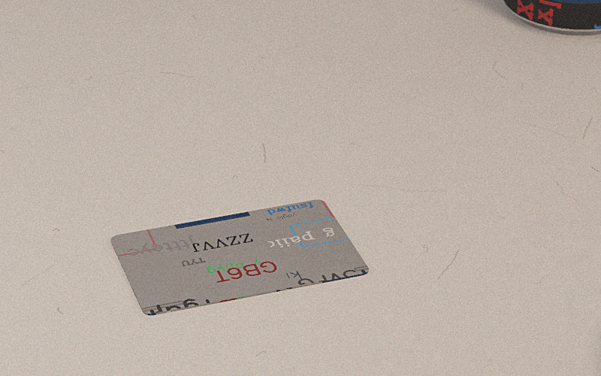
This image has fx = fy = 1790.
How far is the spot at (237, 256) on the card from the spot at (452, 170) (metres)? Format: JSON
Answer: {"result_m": 0.107}
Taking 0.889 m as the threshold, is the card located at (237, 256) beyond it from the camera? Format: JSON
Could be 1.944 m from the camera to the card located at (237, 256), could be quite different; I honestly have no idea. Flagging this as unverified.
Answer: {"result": false}
